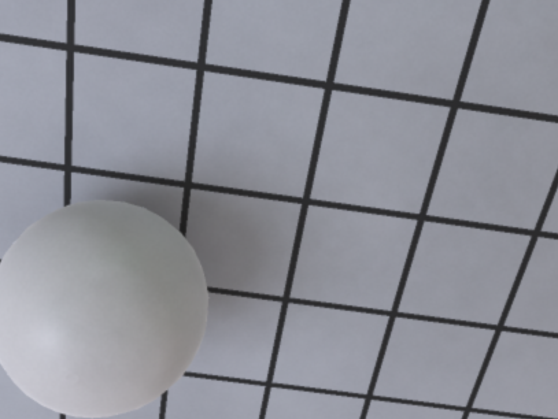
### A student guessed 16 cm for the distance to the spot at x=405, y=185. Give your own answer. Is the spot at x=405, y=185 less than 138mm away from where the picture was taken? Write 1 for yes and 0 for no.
0

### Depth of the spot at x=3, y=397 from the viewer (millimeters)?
about 210mm

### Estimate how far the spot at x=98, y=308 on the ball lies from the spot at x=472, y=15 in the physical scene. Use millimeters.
about 119mm

